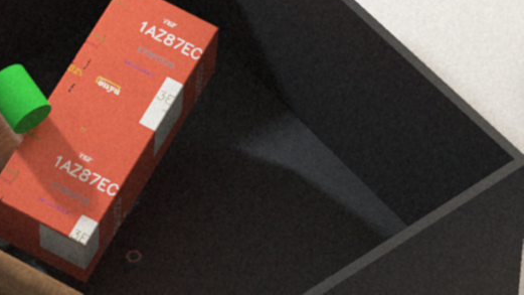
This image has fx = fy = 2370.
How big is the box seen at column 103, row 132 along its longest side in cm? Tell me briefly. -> Approximately 19 centimetres.
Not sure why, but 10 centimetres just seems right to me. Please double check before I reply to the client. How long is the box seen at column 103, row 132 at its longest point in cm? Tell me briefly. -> It's 19 centimetres long.
